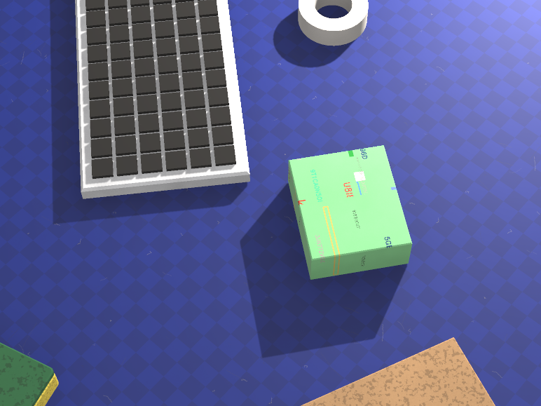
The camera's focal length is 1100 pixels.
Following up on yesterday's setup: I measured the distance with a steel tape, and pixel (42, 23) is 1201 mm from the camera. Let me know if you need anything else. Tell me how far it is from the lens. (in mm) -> 1201
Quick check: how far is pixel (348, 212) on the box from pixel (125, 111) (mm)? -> 257
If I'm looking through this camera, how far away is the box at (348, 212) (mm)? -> 1025
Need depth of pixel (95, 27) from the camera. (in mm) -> 1174
